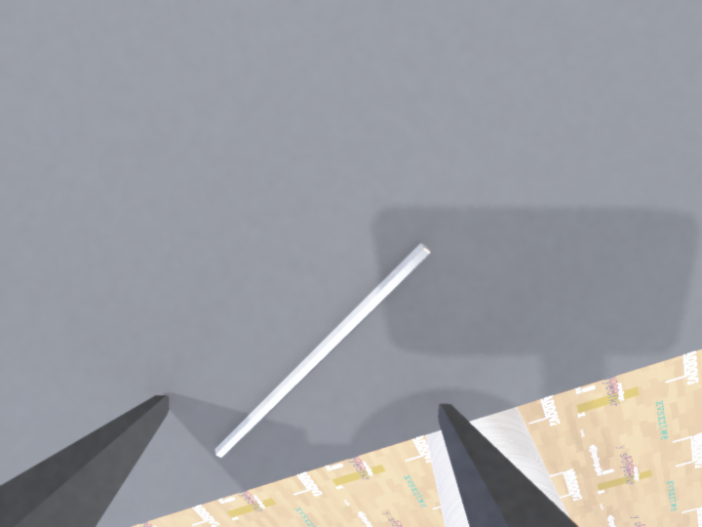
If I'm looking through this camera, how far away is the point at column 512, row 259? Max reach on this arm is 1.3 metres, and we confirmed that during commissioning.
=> 0.095 metres
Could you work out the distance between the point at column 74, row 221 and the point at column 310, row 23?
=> 0.062 metres
